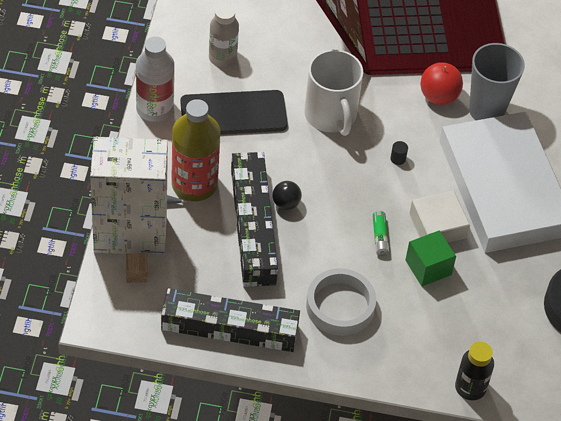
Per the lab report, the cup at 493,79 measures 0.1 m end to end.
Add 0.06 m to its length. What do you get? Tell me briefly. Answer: Going by the figure you gave, it's 0.16 m.
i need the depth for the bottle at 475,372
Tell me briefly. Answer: The bottle at 475,372 is at a depth of 2.16 m.
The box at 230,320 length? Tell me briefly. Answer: The true length of the box at 230,320, not its pixel size, is 0.17 m.
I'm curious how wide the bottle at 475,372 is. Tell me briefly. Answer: Width-wise, the bottle at 475,372 comes in at 0.04 m.
